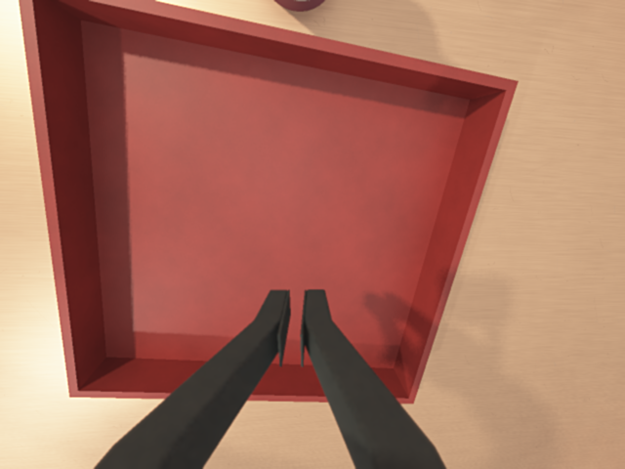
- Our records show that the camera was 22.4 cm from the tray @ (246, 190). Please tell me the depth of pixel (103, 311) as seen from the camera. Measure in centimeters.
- 24.1 cm
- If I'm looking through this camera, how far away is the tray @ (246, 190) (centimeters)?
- 22.4 cm
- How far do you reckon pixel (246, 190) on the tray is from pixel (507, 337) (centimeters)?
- 32.4 cm
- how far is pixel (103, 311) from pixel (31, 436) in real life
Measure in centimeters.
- 17.2 cm
